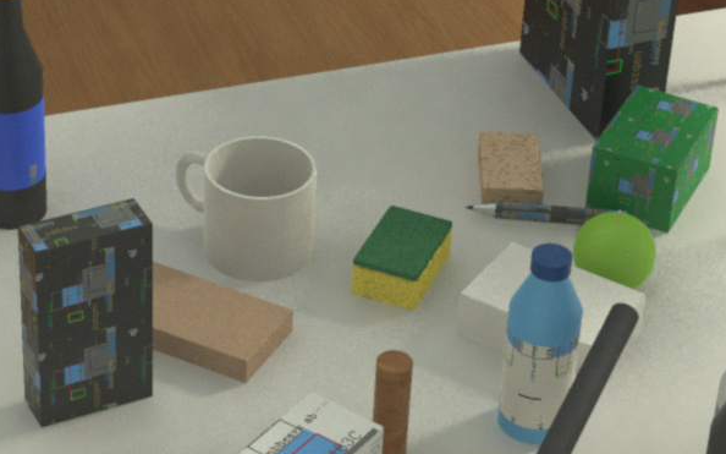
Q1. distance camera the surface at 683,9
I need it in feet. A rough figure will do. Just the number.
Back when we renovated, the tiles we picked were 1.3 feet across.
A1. 10

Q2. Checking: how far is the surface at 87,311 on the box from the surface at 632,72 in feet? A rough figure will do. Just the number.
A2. 2

